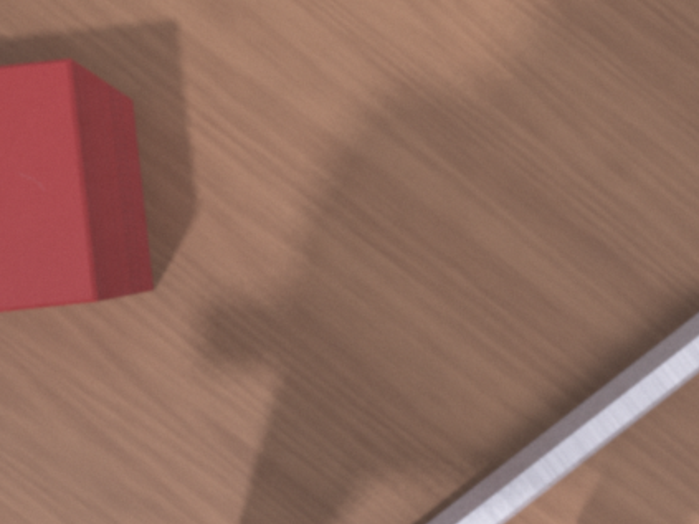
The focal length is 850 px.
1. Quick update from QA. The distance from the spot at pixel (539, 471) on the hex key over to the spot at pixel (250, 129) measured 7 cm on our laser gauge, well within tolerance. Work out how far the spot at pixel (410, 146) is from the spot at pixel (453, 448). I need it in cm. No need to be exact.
approx. 5 cm
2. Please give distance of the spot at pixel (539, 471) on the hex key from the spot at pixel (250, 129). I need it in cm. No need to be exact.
7 cm
